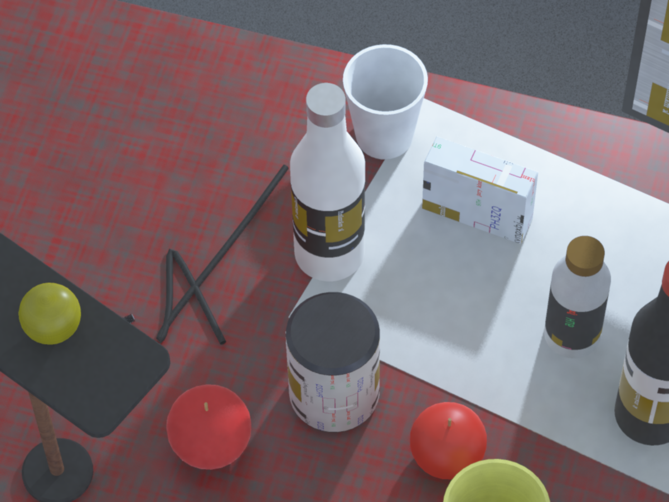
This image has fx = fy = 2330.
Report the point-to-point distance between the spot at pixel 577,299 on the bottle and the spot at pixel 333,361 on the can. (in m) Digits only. 0.2
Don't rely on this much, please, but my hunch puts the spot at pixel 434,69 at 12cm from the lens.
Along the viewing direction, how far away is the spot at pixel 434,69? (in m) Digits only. 3.22
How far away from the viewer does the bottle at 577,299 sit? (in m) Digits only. 1.85
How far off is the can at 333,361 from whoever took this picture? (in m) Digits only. 1.81
